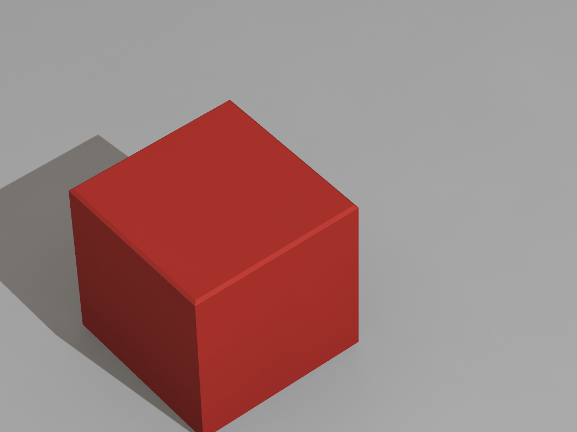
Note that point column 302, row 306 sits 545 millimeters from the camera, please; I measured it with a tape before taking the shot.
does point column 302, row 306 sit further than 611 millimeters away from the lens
no
